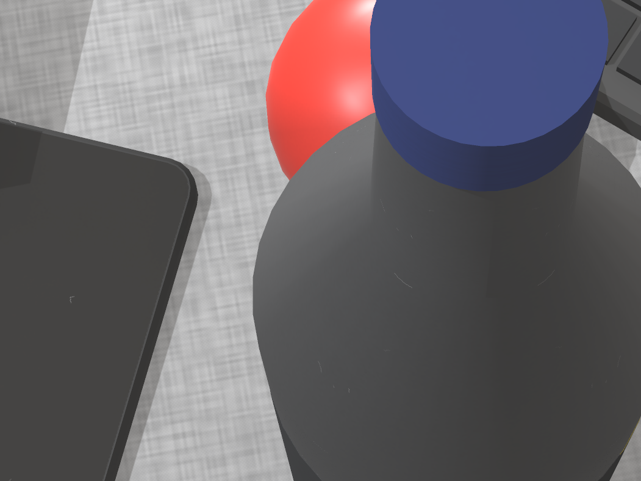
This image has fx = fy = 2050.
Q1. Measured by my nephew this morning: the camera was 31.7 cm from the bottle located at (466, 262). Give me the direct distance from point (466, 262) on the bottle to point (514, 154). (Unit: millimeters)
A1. Roughly 47 millimetres

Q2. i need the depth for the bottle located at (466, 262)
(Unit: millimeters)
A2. 317 millimetres

